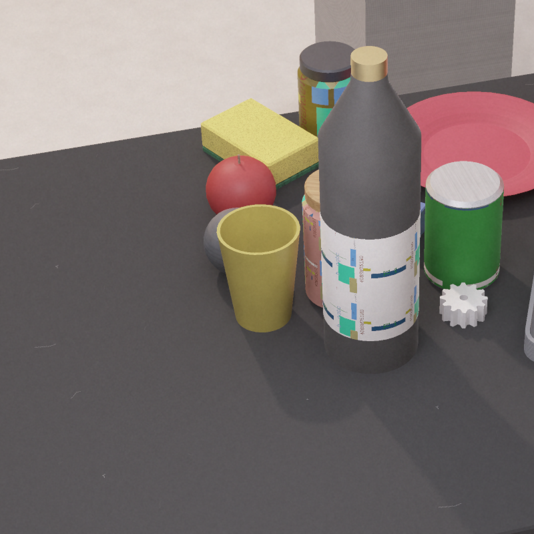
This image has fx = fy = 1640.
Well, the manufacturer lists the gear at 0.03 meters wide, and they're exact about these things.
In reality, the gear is 0.03 meters wide.
